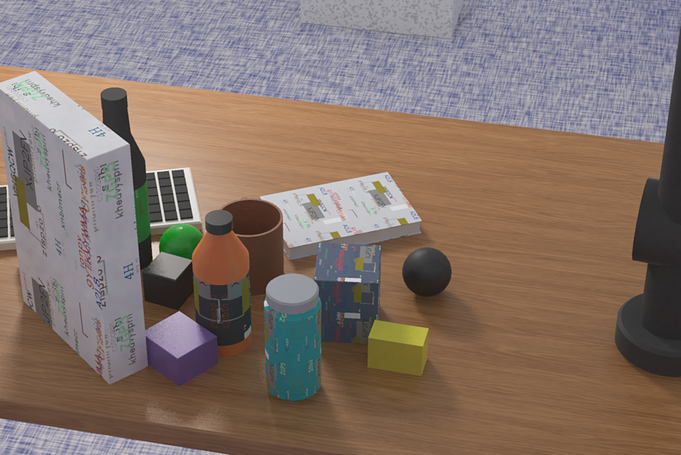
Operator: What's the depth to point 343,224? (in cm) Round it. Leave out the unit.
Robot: 194
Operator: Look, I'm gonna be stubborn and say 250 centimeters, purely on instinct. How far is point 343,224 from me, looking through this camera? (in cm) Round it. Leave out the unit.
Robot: 194
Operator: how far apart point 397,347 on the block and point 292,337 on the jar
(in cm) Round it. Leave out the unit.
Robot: 14
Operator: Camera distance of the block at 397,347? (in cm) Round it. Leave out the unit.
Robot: 172
